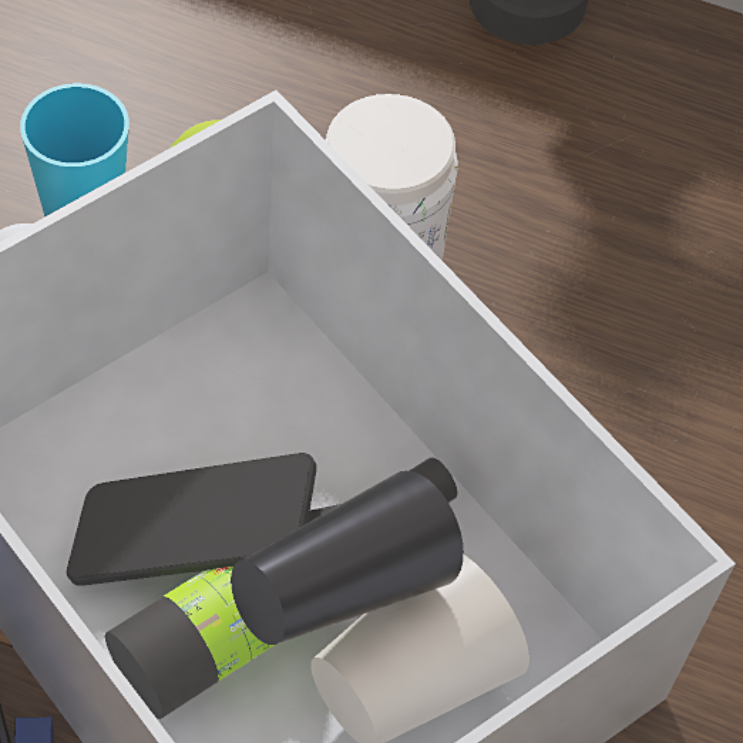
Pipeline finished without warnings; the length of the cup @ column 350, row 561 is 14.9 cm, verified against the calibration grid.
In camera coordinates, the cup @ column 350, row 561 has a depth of 114.3 cm.
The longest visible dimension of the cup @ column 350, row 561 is 14.9 cm.
